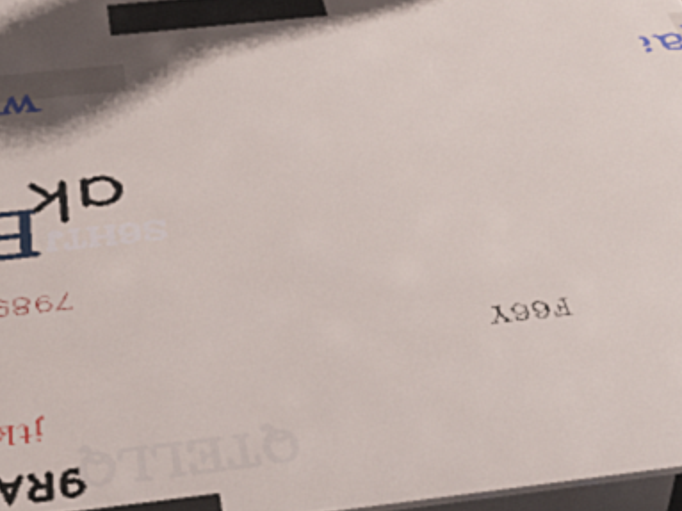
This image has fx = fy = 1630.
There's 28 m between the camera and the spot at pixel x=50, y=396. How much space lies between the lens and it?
Roughly 28 cm. The 28 m figure must have the wrong number or unit.
